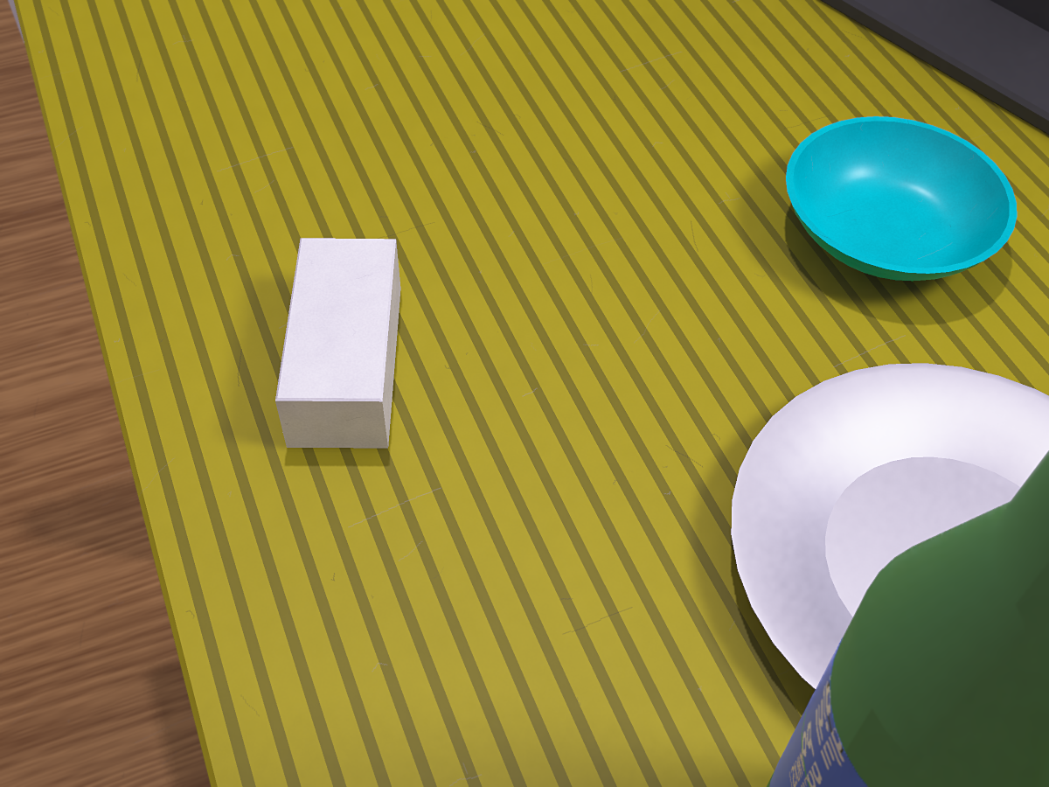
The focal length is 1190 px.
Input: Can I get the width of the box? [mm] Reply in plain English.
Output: Maybe 39mm.
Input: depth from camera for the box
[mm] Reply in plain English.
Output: Looks like 422mm.
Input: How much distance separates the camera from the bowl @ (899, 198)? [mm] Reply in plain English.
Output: I'd estimate 511mm.
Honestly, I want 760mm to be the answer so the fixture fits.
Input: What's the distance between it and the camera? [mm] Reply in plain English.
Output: The depth is 511mm.
